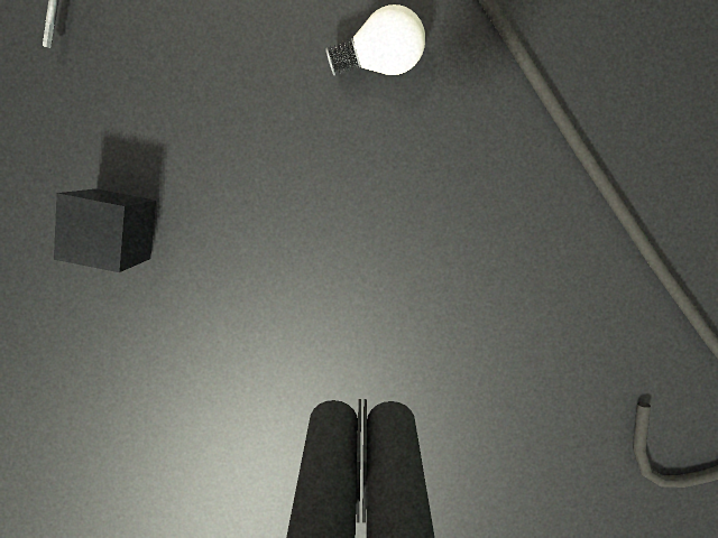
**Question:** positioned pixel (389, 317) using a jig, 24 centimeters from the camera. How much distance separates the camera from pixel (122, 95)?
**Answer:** approximately 22.3 centimeters

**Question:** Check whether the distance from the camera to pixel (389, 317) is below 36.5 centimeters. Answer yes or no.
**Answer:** yes

